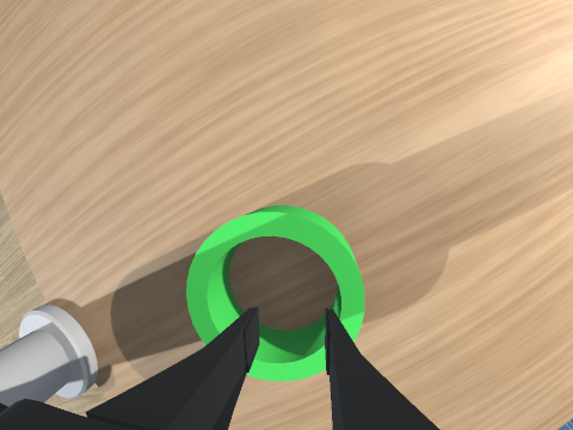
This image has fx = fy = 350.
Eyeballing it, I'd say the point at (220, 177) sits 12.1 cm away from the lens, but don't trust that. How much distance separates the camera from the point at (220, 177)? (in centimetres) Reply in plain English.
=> Looks like 23.3 cm.
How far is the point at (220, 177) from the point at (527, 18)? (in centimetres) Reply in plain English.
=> About 26.6 cm.
